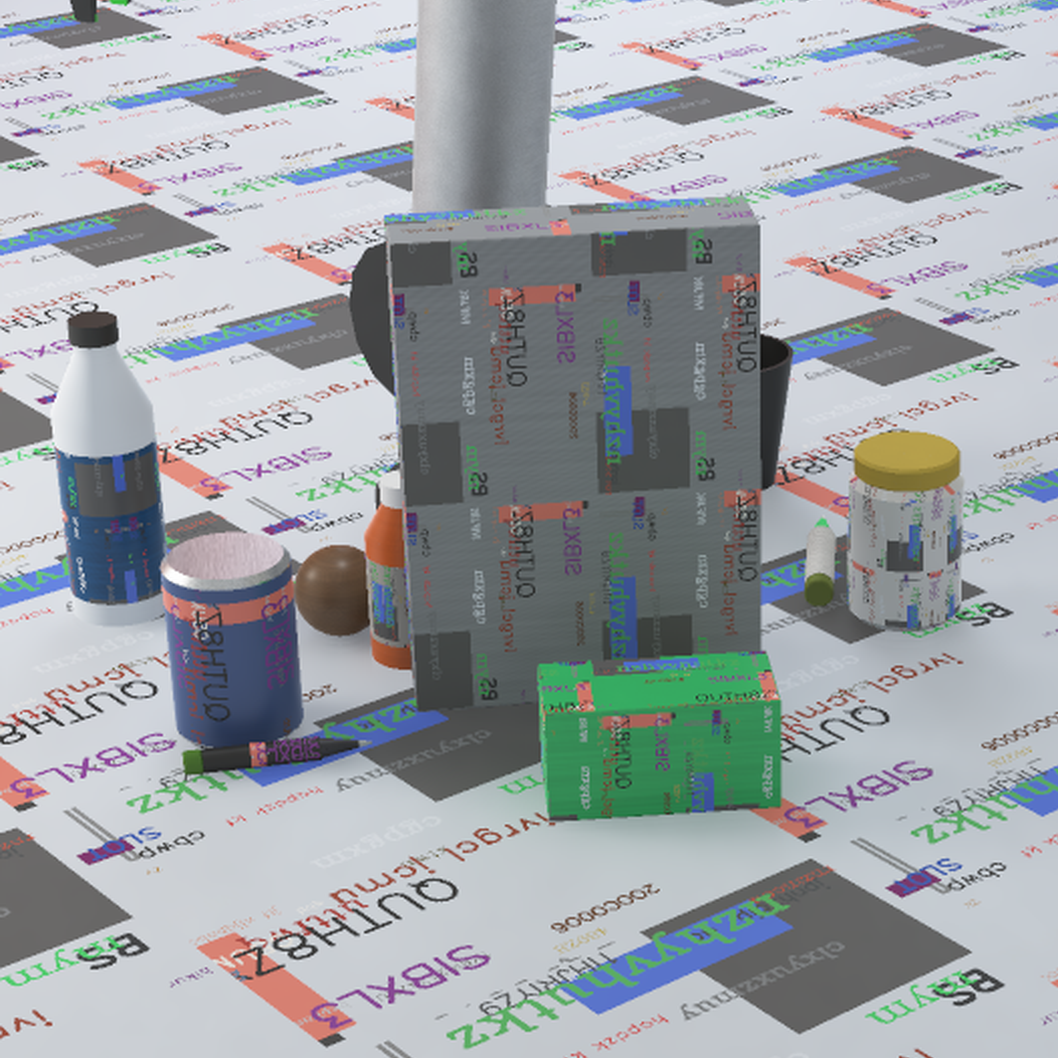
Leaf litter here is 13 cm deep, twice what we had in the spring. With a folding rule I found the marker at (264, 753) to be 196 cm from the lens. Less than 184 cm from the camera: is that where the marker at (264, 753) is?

no

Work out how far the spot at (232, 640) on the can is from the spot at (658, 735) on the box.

approx. 28 cm

